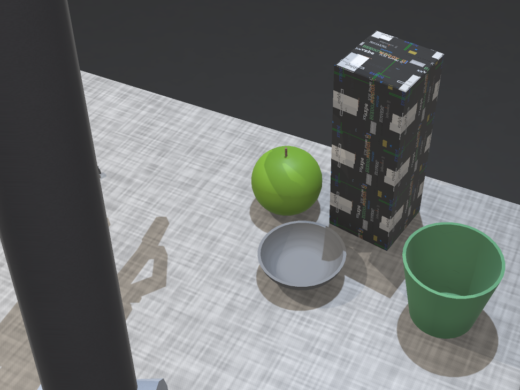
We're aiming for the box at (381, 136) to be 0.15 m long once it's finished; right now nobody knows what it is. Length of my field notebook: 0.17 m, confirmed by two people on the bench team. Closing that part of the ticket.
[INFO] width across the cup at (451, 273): 0.09 m
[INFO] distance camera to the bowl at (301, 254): 0.71 m
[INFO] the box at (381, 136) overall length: 0.21 m
